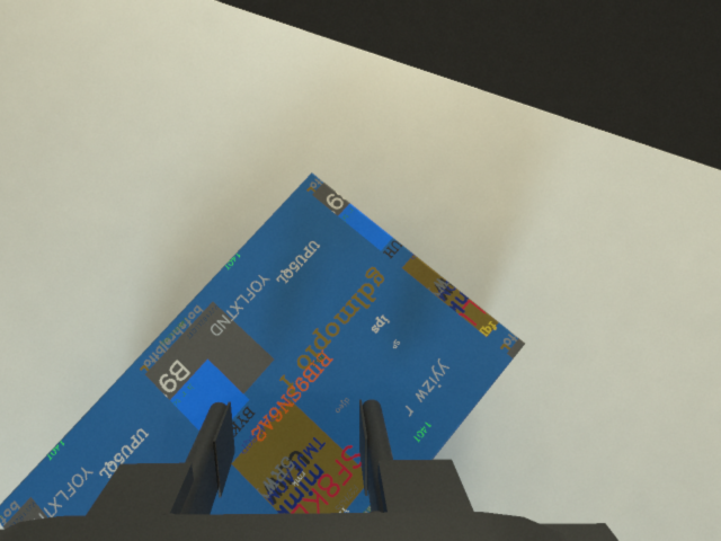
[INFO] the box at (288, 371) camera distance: 14 cm.
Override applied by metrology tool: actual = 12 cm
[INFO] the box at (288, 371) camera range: 12 cm.
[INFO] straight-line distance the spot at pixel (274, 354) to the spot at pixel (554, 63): 113 cm.
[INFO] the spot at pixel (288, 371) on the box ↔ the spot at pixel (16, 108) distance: 20 cm.
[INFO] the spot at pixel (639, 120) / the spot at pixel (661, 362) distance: 102 cm.
